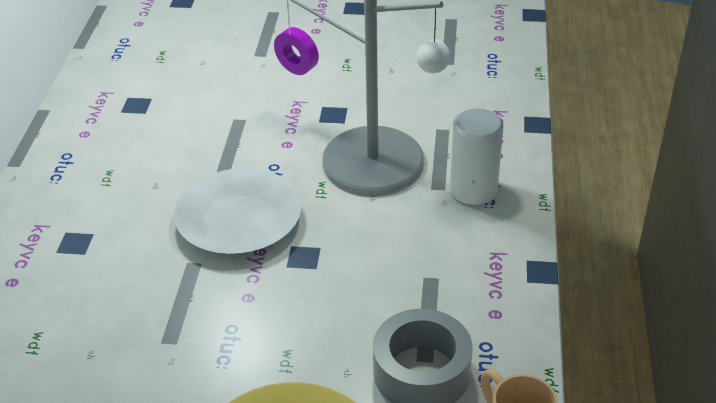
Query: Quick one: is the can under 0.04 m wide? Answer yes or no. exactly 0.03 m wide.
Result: Yes
